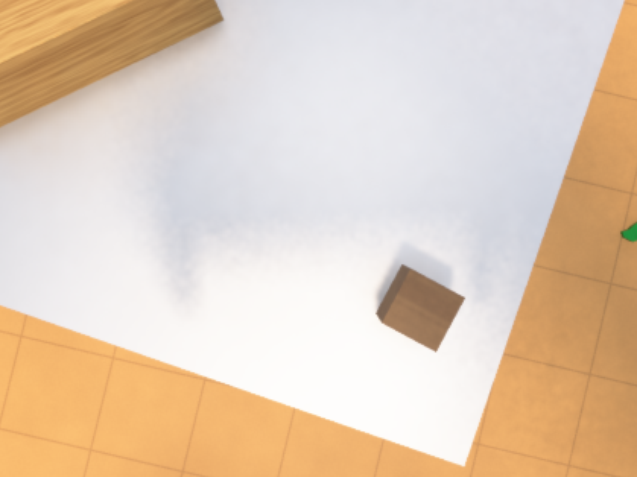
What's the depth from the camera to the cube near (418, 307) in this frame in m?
0.222m

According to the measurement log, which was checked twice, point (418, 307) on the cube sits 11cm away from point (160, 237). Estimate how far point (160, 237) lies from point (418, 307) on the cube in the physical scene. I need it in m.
0.11m

